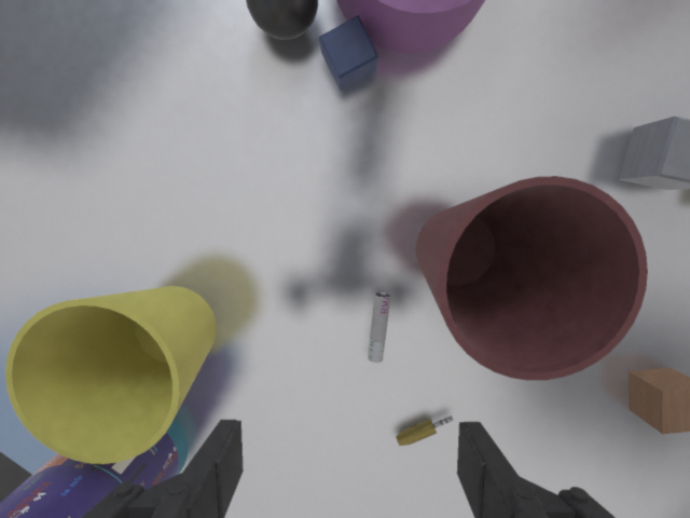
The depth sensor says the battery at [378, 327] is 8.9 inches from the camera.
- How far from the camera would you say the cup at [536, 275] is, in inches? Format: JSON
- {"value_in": 7.2}
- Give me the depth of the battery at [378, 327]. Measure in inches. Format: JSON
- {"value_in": 8.9}
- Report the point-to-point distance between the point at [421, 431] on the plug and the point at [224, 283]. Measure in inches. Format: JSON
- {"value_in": 6}
